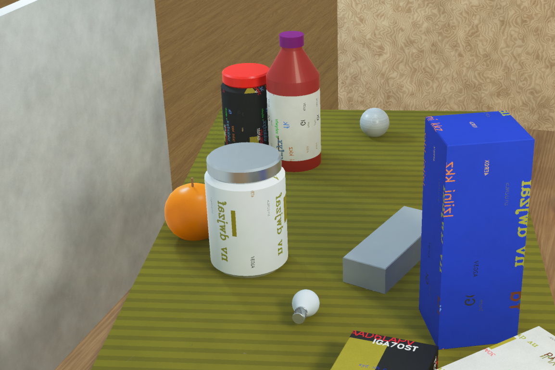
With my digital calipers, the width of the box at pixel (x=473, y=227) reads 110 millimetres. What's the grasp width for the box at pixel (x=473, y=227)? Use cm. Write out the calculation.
Physical span = 11.0 cm, as given
There's nothing to calculate: the width is 11.0 cm.
